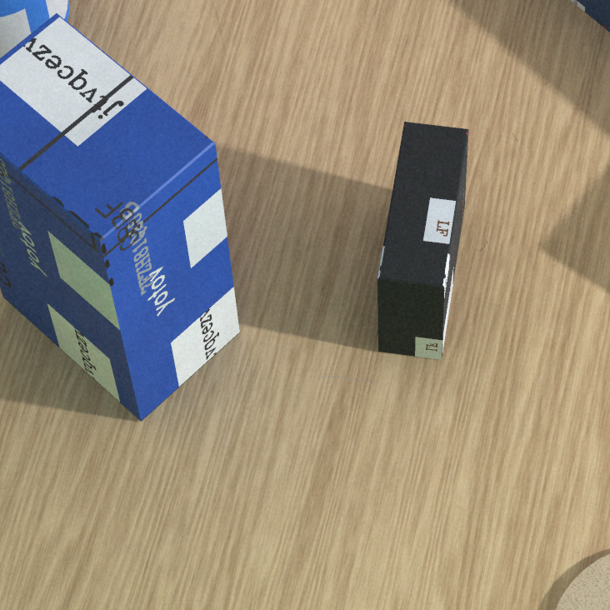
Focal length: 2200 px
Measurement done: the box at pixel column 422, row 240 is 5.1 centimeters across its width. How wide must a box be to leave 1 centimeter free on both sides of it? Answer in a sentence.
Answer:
That would be 7.1 centimeters.
